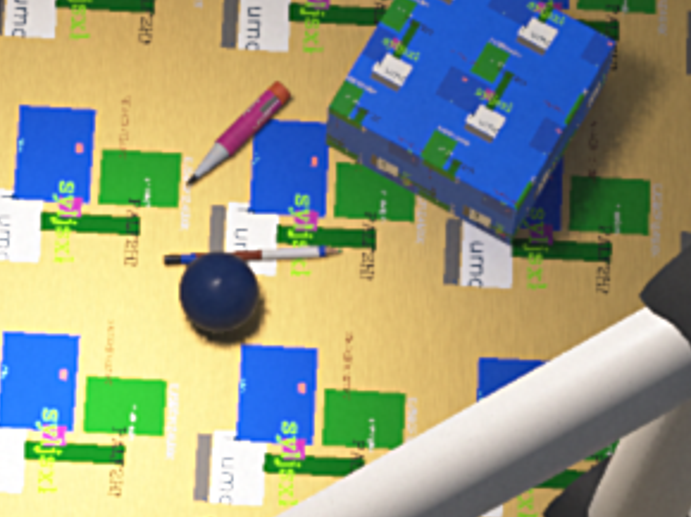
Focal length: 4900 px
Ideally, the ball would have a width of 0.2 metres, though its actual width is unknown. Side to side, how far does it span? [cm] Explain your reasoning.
Depth ≈ 339.7 cm
Edges: (179, 290), (258, 290)
Size in the image = 258 - 179 = 79 px
Real size = depth * size in the image / focal length = 339.7 * 79 / 4900 = 5.5 cm
